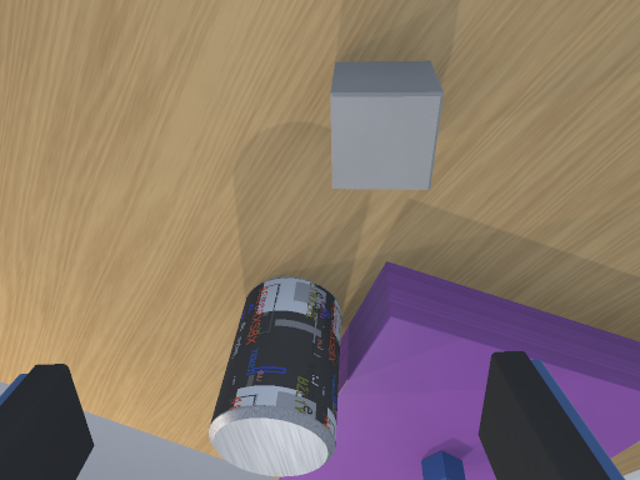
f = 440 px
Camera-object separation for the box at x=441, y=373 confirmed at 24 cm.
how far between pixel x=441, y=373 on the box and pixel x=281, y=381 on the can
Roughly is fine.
Approximately 9 cm.

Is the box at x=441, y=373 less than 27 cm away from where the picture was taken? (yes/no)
Yes.

